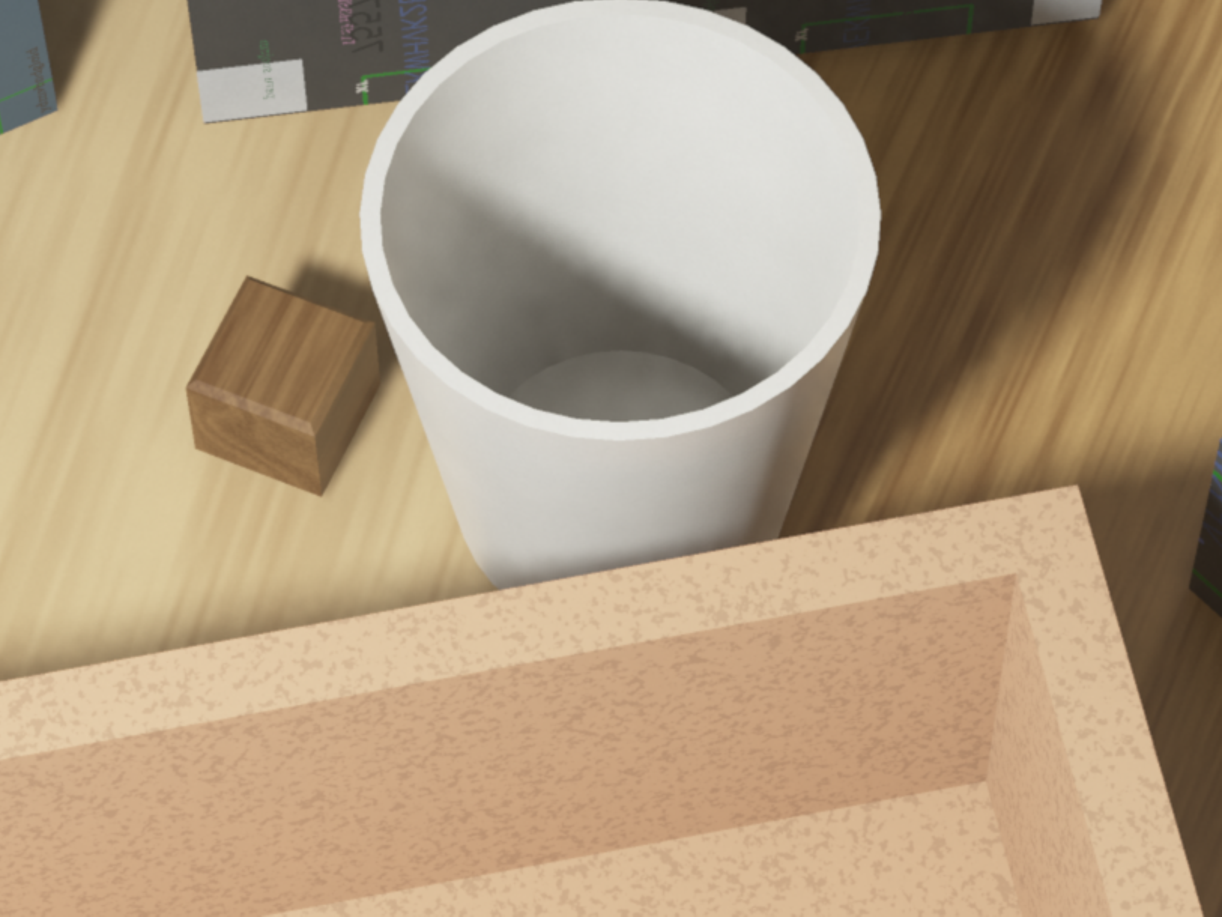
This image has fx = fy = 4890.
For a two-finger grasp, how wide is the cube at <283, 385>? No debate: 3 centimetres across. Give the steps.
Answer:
True size ≈ 3.0 cm (given)
Answer: 3.0 cm
